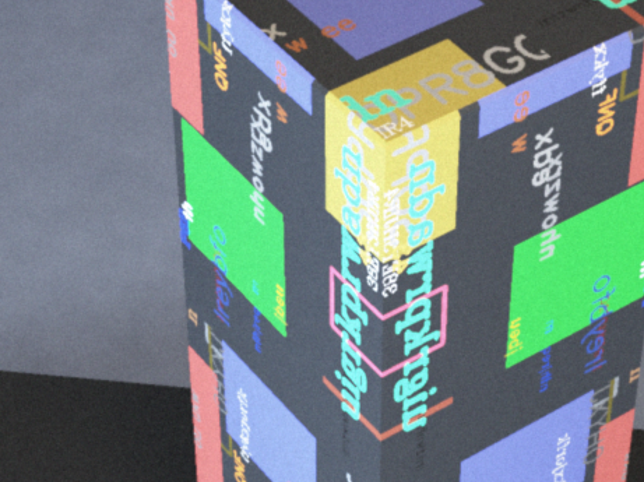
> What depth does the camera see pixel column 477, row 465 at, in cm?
about 43.5 cm
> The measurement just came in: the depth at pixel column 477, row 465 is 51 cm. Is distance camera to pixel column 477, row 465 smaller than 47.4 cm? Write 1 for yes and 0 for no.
0
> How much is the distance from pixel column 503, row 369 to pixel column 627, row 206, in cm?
about 4.6 cm
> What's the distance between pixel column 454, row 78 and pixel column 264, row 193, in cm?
about 6 cm
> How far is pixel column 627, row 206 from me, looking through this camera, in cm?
about 48.6 cm
